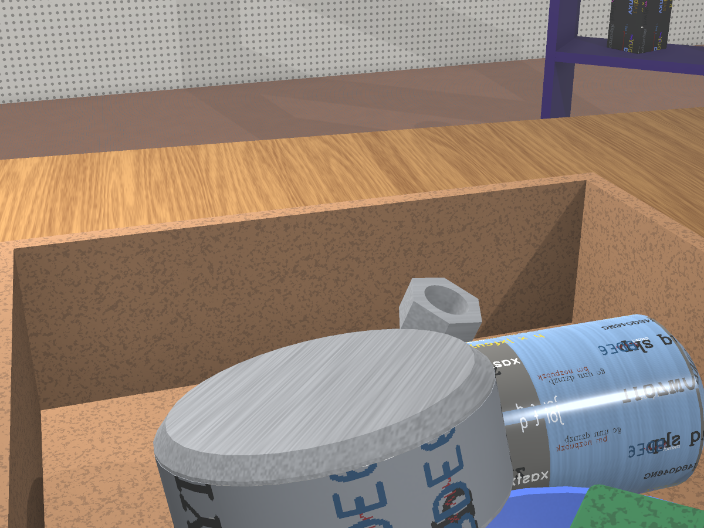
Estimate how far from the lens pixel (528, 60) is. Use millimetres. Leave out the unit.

3976

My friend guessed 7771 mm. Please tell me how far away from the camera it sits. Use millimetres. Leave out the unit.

3976

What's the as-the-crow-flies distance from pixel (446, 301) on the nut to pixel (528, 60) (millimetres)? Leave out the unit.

3798

